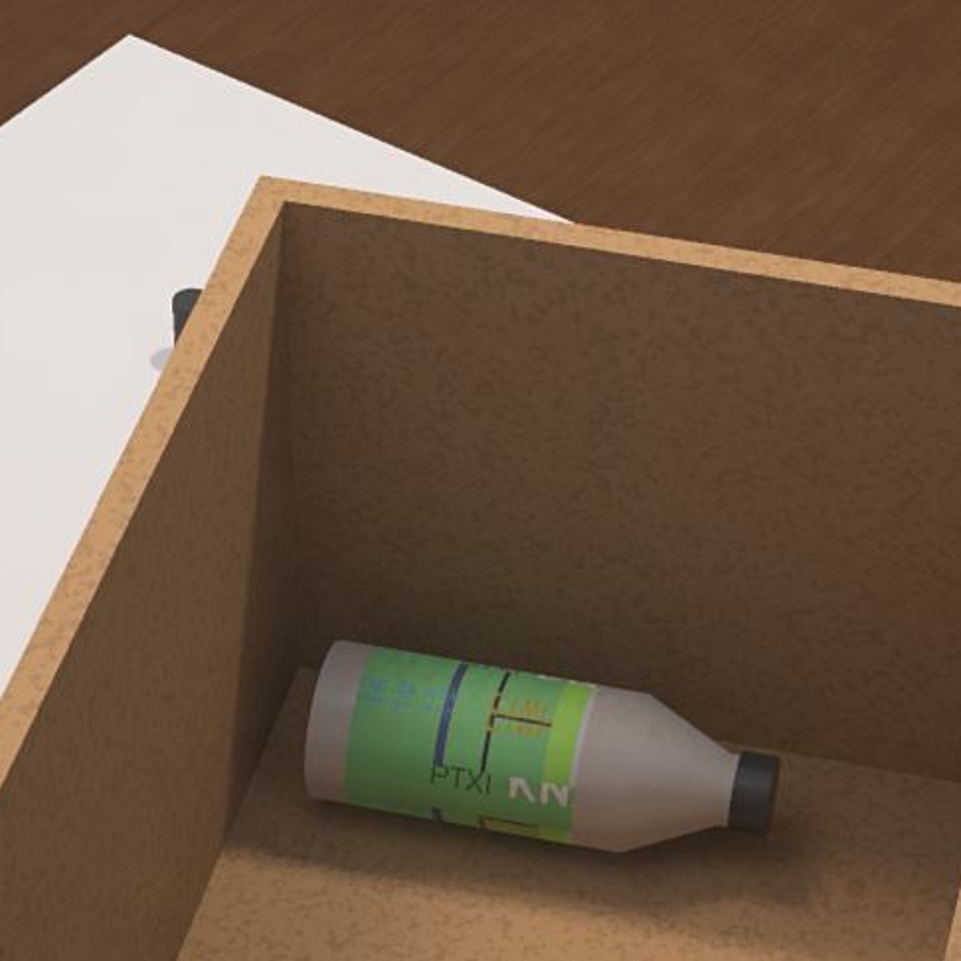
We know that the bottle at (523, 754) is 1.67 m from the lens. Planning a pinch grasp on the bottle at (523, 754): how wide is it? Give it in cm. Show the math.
Depth ≈ 167.0 cm, as given
Edges: (528, 836), (556, 678)
Apparent span = √((556 - 528)² + (836 - 678)²) = 160 px
Focal length ≈ 3950 px
Real span = depth × apparent span / focal length = 167.0 × 160 / 3950 = 6.8 cm
